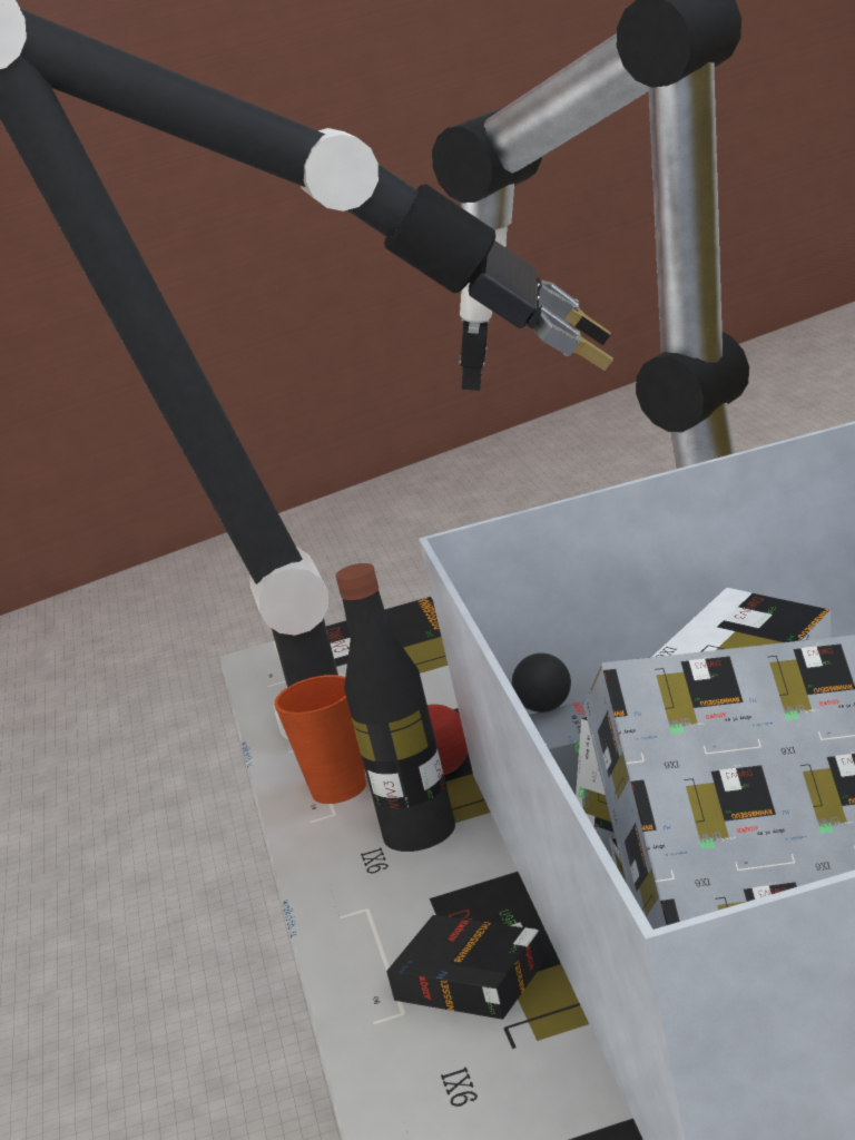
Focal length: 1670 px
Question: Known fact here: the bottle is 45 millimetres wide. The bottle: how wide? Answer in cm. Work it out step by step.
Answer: Real span ~ 4.5 cm (given)
So the width is 4.5 cm.
